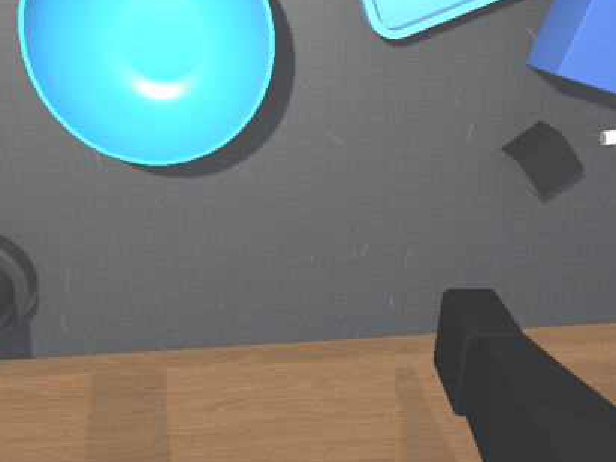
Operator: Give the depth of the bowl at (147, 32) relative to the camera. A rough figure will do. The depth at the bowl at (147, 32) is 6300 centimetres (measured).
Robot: I think there's been a mix-up: it looks like 40 centimetres, not 6300 centimetres.
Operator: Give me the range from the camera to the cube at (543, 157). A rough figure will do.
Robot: Around 42 centimetres.
